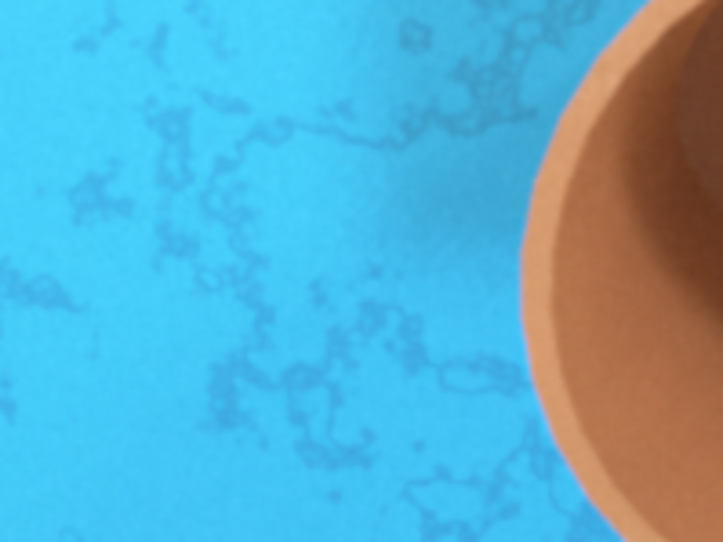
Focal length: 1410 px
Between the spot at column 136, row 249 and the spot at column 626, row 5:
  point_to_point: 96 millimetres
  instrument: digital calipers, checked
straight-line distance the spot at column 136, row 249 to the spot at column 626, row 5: 96 millimetres
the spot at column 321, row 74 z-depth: 244 millimetres
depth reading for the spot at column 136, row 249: 261 millimetres
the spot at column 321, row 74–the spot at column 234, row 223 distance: 31 millimetres
